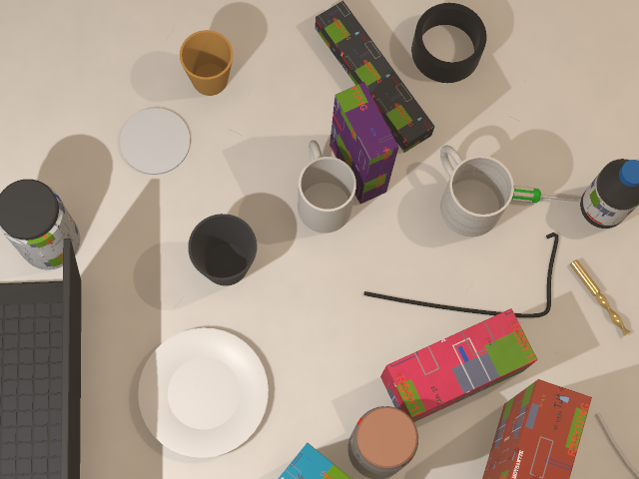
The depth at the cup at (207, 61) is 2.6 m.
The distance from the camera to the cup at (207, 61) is 2.6 m.
